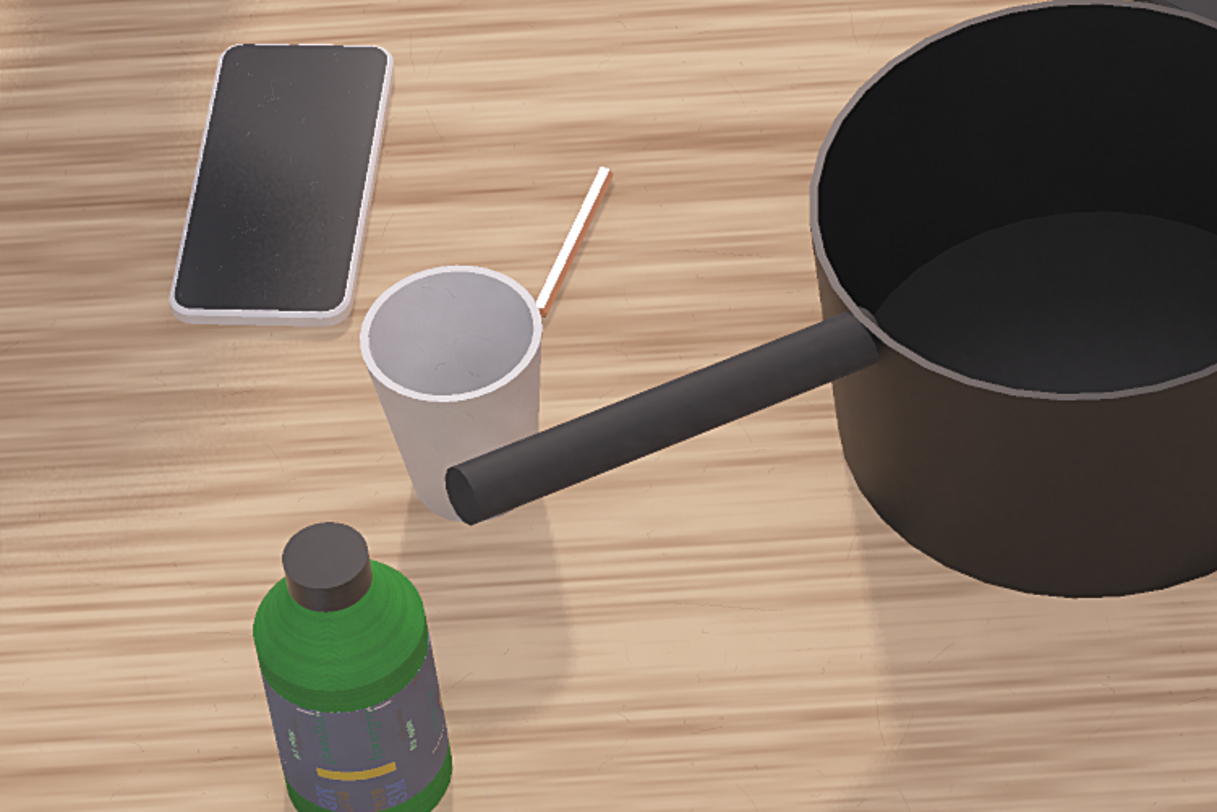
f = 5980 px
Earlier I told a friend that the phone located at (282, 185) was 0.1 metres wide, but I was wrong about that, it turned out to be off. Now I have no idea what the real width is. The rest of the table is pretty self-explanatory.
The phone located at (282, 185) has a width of 0.07 metres.
